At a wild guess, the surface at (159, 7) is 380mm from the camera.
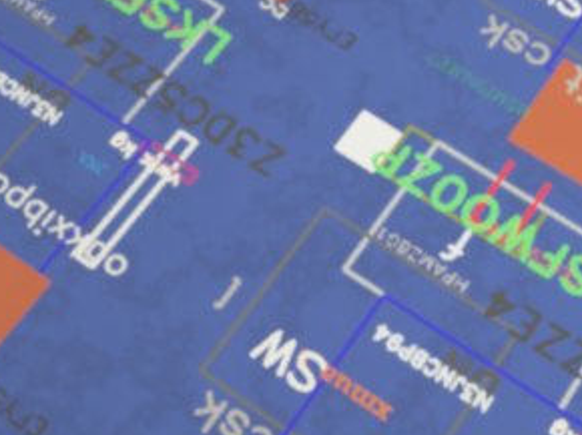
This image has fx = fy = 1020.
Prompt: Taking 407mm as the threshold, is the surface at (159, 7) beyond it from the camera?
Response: Yes

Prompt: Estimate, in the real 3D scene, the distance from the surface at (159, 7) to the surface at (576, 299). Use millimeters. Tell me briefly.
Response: approx 230mm

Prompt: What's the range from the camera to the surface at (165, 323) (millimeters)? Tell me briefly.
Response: Close to 419mm.

